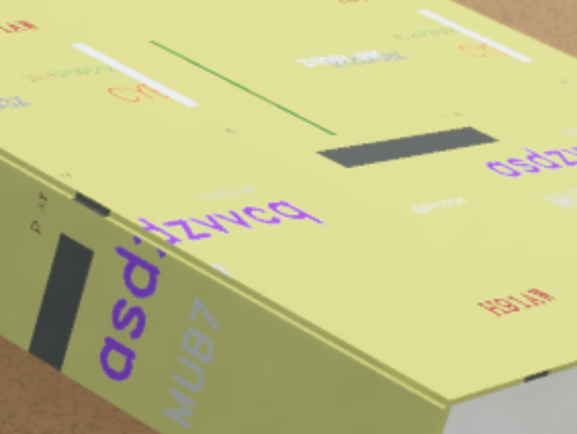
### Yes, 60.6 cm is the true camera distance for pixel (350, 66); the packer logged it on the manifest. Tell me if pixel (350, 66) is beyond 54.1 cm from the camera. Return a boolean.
true

